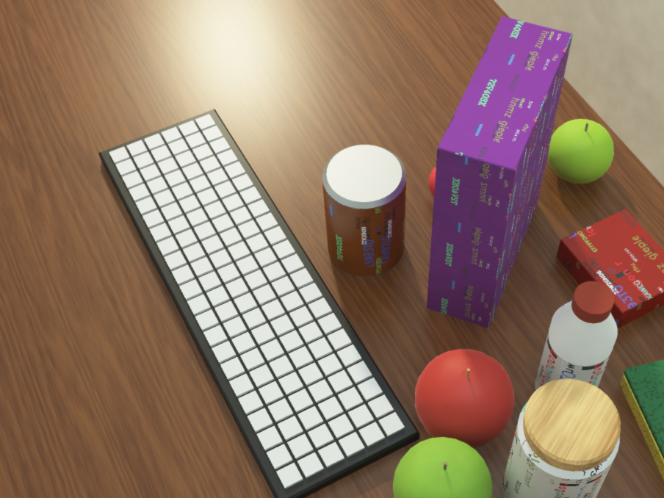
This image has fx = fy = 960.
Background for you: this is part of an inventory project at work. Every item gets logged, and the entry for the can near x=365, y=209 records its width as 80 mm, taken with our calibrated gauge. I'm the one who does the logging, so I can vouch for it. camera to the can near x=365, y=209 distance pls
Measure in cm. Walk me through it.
True size = 8.0 cm (given)
Opposite edges: (325, 210), (405, 210)
Size in pixels = 405 − 325 = 80 px
Depth = focal length × true size ÷ size in pixels = 960 × 8.0 ÷ 80 = 96.0 cm
